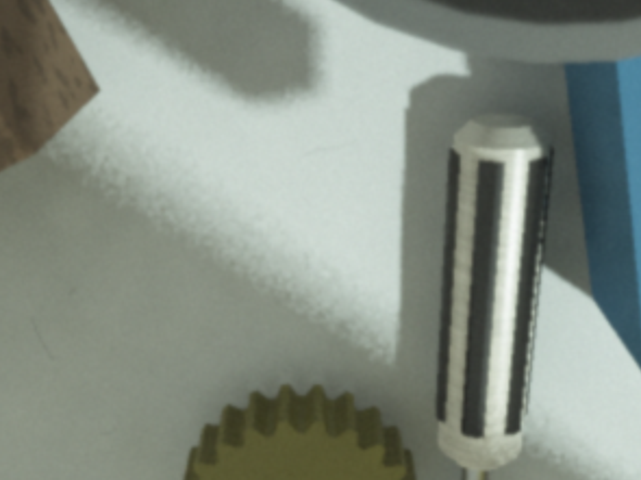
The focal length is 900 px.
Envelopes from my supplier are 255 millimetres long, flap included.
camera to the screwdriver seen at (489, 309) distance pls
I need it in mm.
163
